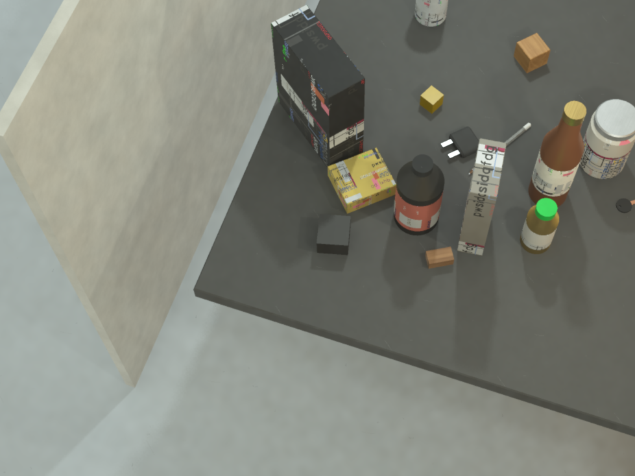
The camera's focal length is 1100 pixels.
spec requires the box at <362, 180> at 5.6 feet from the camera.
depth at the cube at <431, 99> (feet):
5.8
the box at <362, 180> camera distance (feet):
5.5
